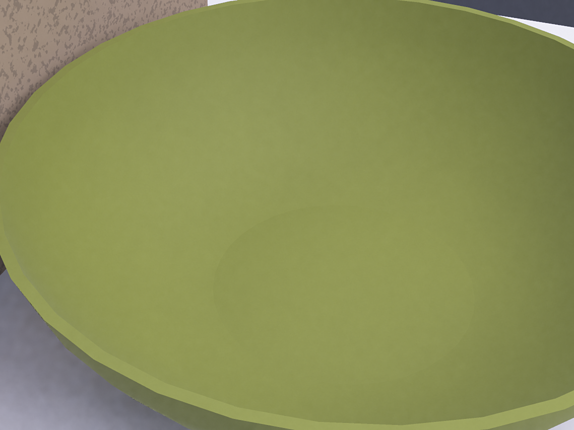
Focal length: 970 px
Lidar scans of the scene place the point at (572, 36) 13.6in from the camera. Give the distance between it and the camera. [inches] 13.6in.
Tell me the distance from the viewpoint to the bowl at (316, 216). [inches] 10.2in.
